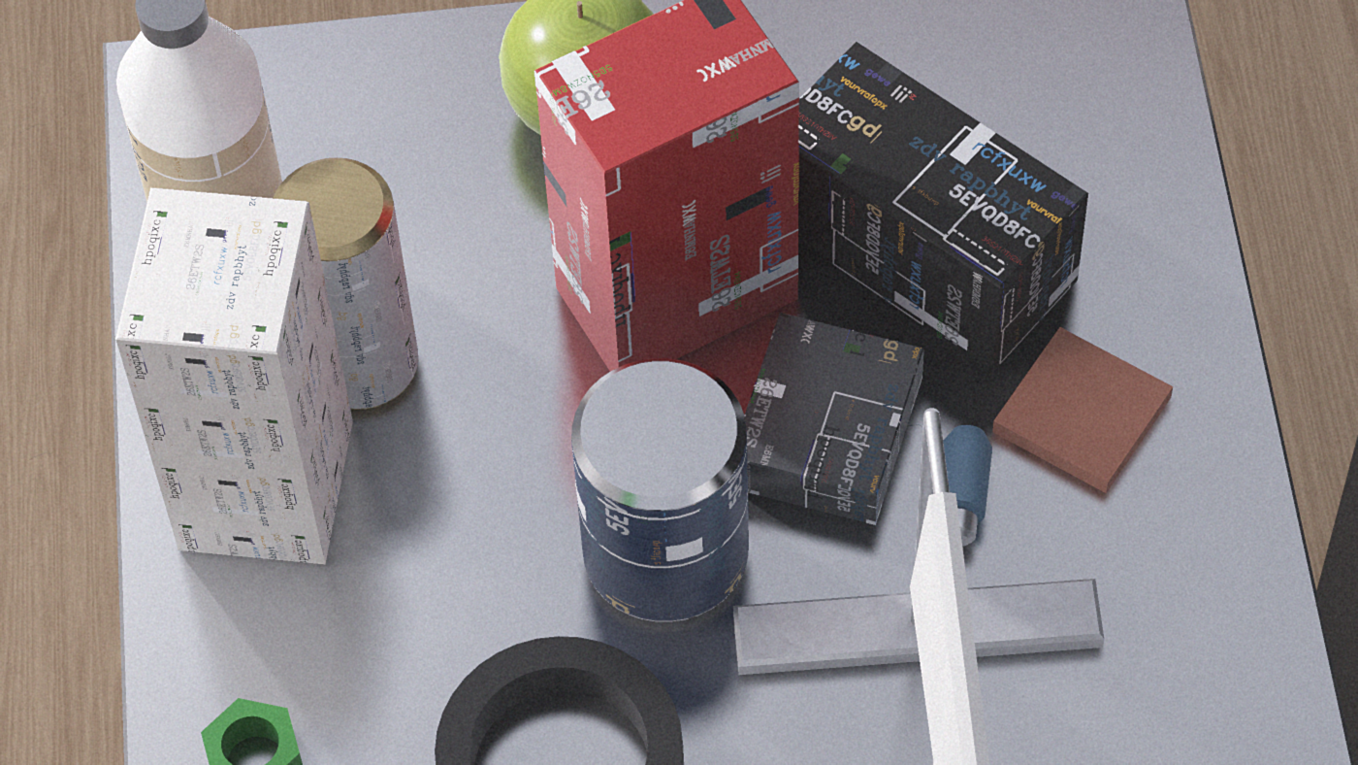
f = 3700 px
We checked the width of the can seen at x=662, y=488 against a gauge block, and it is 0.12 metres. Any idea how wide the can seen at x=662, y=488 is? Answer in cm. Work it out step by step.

Actual size ~ 12.0 cm (as stated)
So the width is 12.0 cm.
